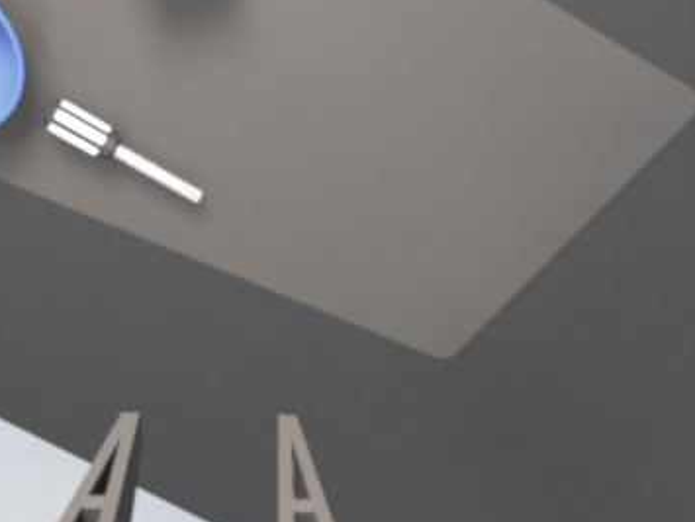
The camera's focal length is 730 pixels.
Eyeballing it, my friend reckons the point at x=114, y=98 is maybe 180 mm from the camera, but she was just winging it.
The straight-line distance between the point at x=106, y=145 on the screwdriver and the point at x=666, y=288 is 426 mm.
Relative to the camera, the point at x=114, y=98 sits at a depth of 451 mm.
